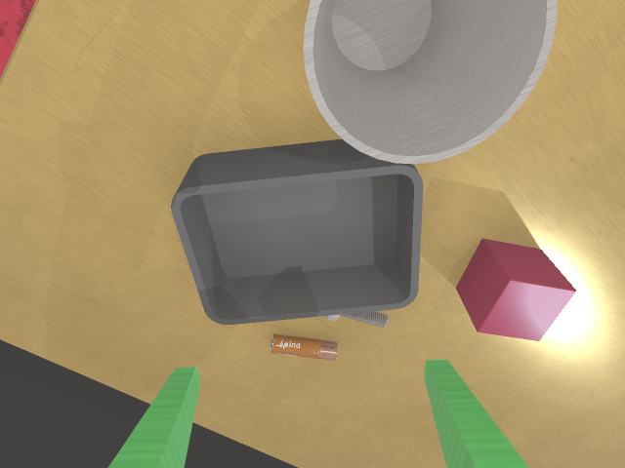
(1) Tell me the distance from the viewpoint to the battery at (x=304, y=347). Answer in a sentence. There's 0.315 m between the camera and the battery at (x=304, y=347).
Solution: The depth is 0.315 m.
